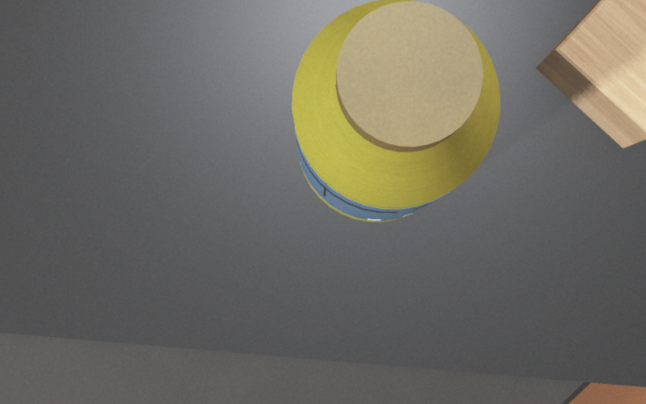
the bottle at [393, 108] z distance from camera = 0.277 m
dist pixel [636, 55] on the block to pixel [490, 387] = 0.114 m
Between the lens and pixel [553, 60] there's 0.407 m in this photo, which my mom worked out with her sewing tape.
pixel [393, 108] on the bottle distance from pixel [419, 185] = 0.04 m
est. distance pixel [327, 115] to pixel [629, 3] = 0.132 m
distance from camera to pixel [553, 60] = 0.407 m
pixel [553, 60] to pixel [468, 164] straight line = 0.101 m
